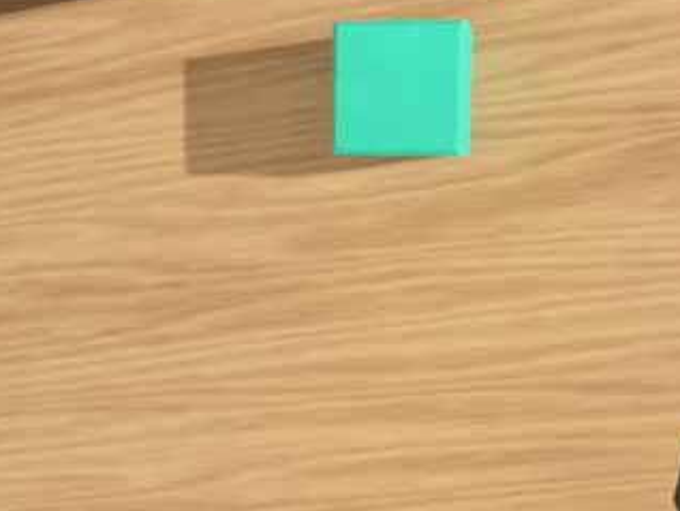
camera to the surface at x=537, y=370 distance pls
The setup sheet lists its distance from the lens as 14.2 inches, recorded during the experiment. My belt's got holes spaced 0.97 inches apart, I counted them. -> That's given as 14.2 inches.
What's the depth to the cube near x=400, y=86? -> The depth is 12.2 inches.
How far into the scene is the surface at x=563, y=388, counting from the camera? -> It's 14.2 inches away.
